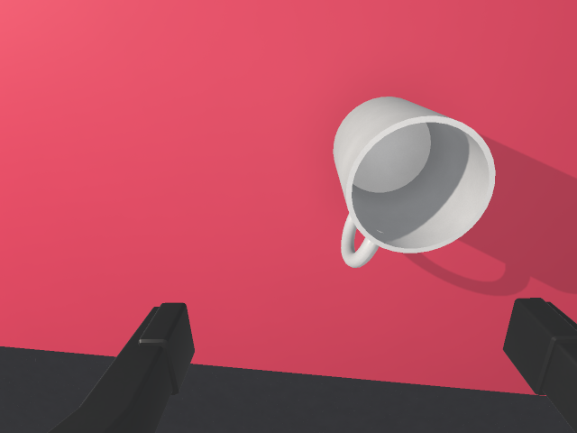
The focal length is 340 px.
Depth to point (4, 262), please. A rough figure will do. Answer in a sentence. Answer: Point (4, 262) sits about 33 centimeters away.
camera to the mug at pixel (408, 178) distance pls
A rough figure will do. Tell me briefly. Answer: 27 centimeters, roughly.
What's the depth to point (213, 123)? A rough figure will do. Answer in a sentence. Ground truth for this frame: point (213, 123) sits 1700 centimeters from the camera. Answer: I think there's been a mix-up: it looks like 27 centimeters, not 1700 centimeters.
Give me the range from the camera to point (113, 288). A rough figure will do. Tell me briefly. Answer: Somewhere near 34 centimeters.
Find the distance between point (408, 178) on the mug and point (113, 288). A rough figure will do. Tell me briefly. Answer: Around 30 centimeters.
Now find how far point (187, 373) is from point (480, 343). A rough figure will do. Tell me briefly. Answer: About 155 centimeters, straight-line.
